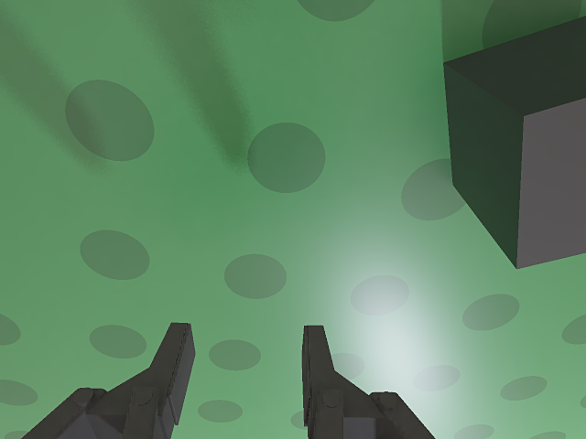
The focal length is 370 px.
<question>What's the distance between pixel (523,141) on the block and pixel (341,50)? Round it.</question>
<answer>2 inches</answer>
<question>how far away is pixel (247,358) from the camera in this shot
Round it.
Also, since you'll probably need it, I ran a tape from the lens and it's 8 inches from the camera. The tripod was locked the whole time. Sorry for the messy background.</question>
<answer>8 inches</answer>
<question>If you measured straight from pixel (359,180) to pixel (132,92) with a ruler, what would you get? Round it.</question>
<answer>3 inches</answer>
